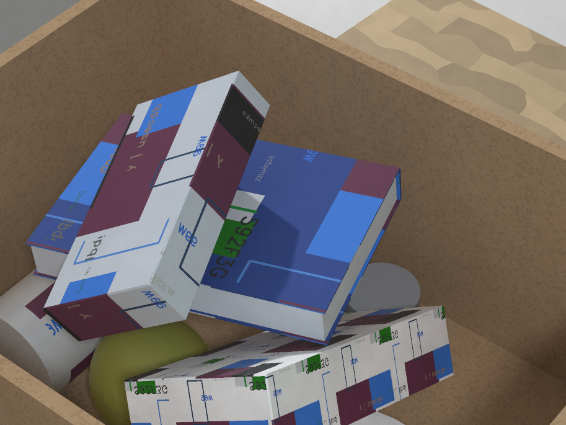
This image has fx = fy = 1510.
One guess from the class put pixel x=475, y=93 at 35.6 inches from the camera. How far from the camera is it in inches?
43.9
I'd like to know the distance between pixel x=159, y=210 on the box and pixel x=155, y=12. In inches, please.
9.4
